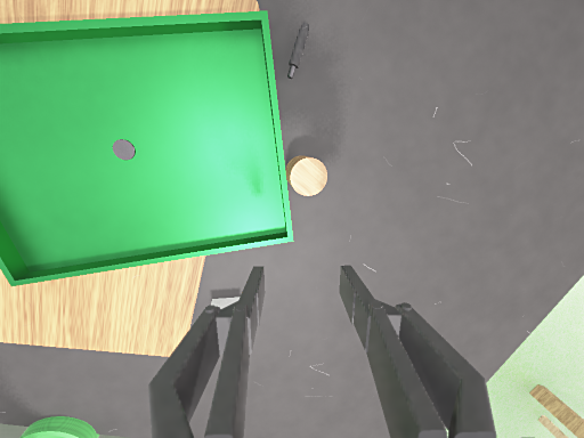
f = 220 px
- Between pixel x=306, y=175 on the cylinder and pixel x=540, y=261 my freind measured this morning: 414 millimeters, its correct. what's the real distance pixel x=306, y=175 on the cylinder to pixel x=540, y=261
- 414 millimeters
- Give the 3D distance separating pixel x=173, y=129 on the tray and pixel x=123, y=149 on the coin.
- about 51 millimeters
